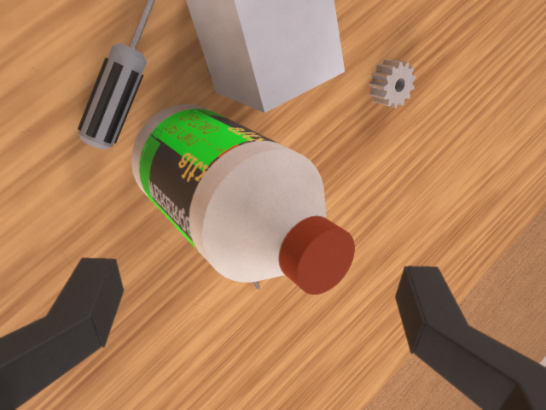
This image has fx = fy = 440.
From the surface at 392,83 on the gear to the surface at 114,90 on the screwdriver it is 0.21 metres.
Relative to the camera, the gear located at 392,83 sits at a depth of 0.34 metres.
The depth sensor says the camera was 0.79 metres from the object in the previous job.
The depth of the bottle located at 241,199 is 0.19 metres.
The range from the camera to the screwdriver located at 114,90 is 0.23 metres.
